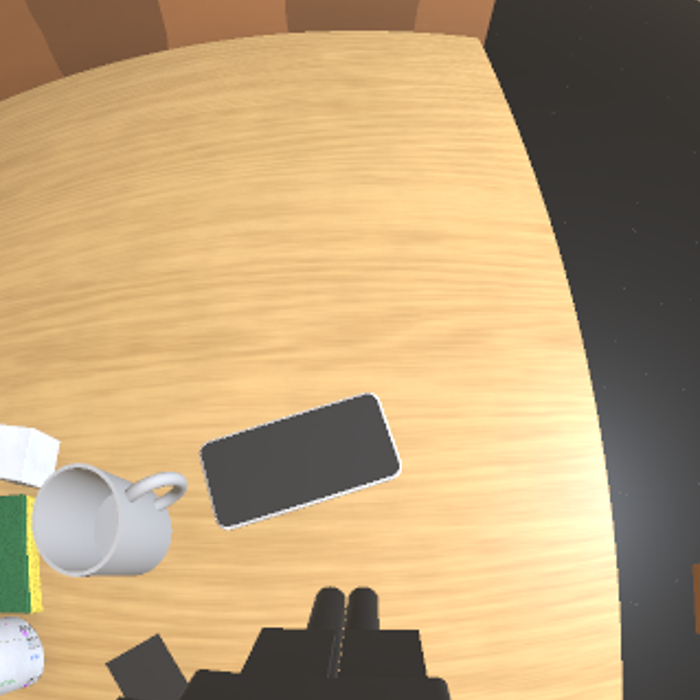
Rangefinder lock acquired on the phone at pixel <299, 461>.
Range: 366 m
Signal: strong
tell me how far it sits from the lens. 366 m can't be right. It looks like about 366 mm.
